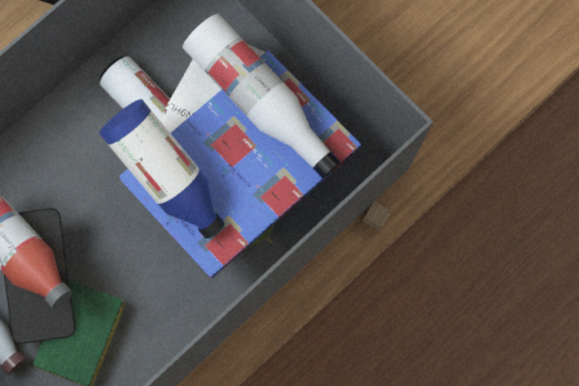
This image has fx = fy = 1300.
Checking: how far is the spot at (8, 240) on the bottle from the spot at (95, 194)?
0.2 metres
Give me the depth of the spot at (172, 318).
1.64 metres
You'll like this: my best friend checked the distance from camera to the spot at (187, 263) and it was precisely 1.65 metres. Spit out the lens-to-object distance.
1.65 metres
